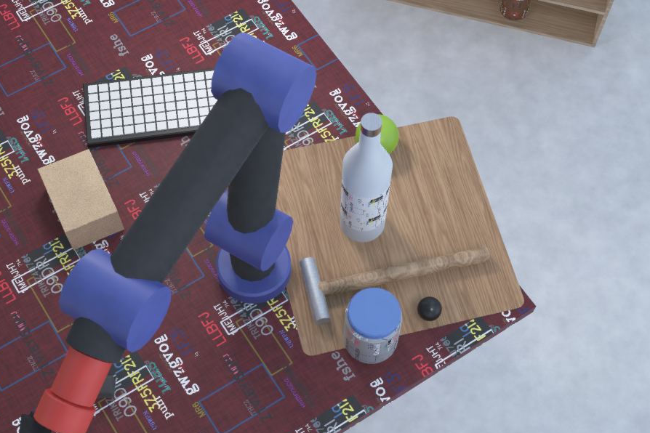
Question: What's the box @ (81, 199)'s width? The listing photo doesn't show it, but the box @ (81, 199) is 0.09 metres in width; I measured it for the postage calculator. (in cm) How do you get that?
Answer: Physical size = 9.0 cm, as given
There's nothing to calculate: the width is 9.0 cm.
